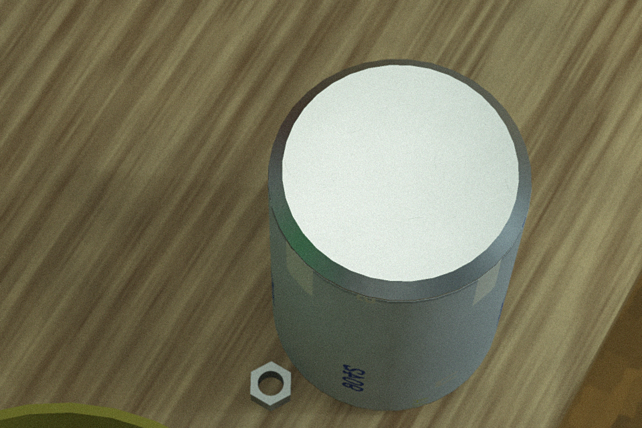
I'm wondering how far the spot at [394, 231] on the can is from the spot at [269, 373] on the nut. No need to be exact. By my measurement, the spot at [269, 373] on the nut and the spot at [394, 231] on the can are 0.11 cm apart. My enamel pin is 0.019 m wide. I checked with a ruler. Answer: I think there's been a mix-up: it looks like 0.11 m, not 0.11 cm.
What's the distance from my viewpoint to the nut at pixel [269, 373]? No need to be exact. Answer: ~0.65 m
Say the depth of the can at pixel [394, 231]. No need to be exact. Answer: ~0.56 m
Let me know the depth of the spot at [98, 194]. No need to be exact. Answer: ~0.68 m
